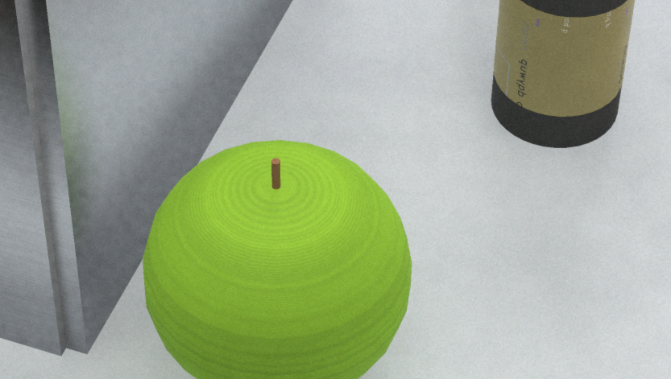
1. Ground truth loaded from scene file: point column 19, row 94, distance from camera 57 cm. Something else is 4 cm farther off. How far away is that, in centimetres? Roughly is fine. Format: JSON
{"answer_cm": 61}
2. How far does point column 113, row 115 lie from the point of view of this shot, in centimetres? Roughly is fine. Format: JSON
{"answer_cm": 62}
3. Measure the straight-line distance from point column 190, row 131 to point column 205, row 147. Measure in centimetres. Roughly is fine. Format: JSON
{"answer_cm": 2}
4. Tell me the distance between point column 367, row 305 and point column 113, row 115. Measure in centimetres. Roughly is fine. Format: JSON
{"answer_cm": 9}
